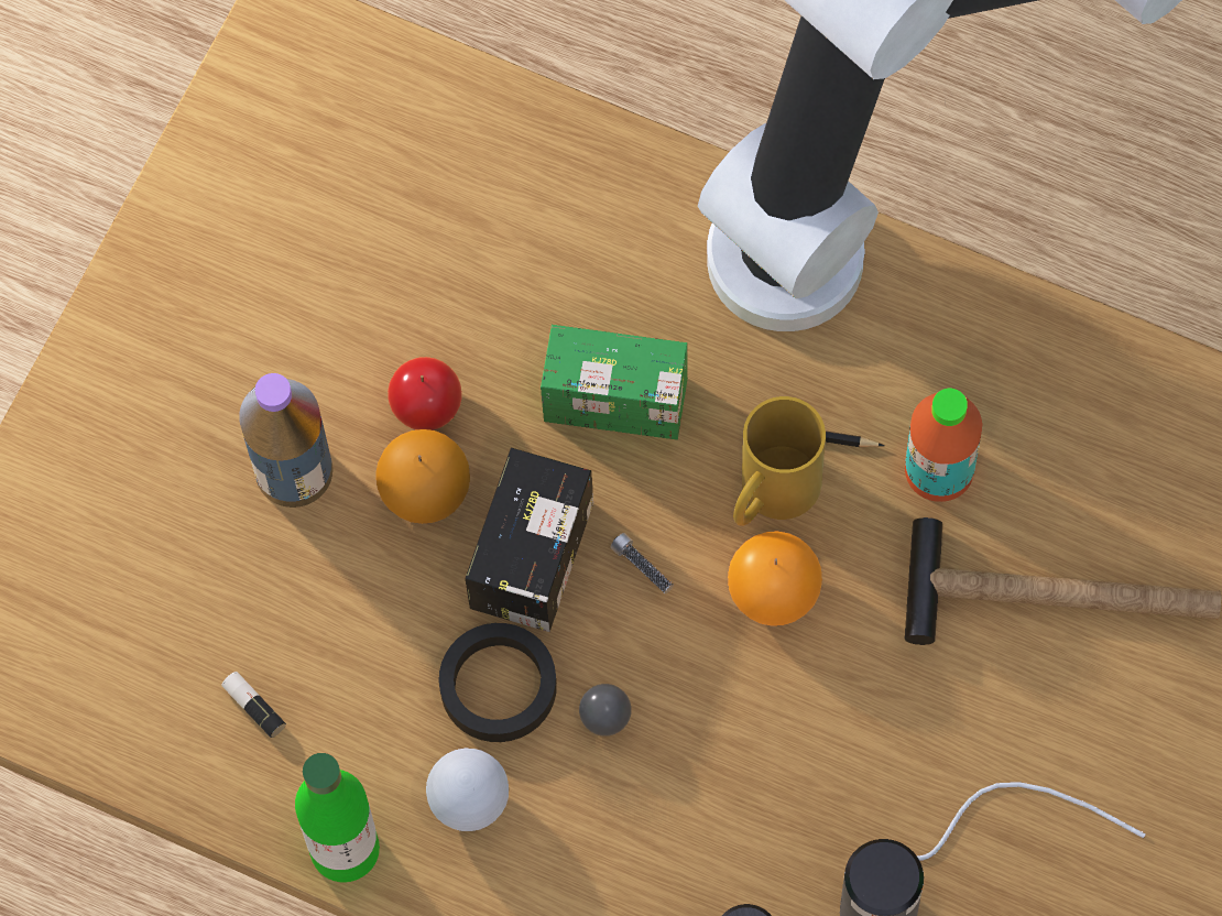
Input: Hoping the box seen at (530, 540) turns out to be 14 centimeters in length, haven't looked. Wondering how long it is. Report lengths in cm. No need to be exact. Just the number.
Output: 15
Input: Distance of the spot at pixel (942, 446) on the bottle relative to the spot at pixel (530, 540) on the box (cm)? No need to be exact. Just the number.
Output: 37
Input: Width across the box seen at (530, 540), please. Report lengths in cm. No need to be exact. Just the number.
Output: 8
